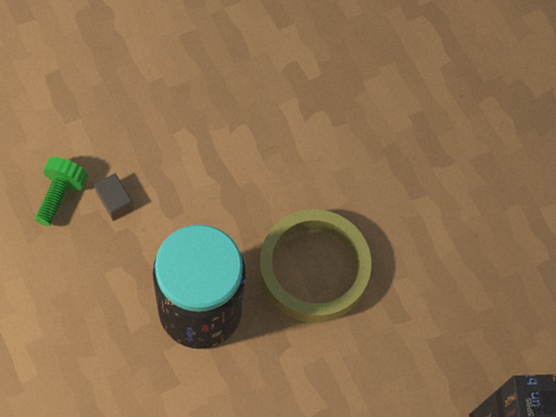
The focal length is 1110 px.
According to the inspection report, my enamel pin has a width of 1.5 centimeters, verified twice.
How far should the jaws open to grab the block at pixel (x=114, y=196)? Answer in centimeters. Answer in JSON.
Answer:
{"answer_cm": 2.2}
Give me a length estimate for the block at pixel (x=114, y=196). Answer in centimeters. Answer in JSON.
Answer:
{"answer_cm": 3.6}
